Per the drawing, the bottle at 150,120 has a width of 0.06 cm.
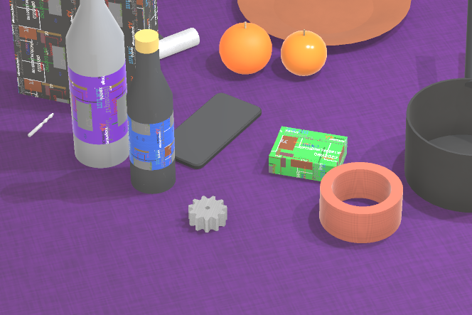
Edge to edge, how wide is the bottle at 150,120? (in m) It looks closer to 0.06 m, so I'd double-check that 0.06 cm.
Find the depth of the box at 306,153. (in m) It's about 2.31 m away.
